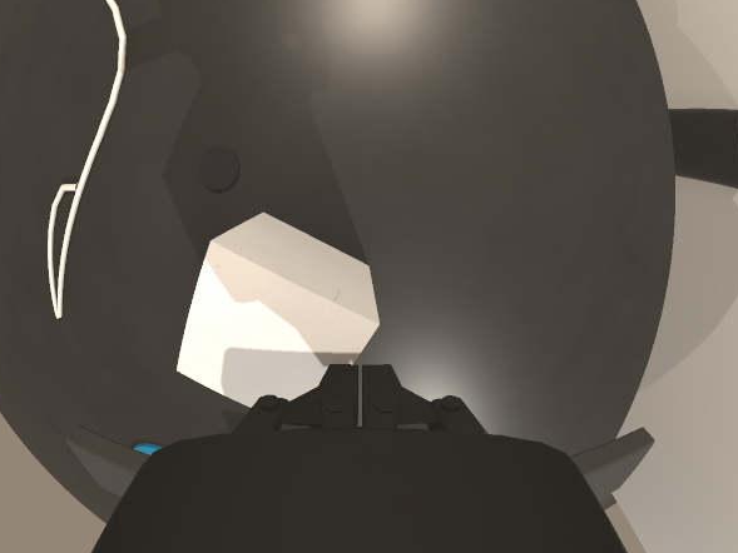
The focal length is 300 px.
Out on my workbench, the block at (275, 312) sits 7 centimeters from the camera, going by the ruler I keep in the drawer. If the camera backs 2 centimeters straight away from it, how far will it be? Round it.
9 centimeters.
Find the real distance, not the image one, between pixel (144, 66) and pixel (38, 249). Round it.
Roughly 13 centimeters.
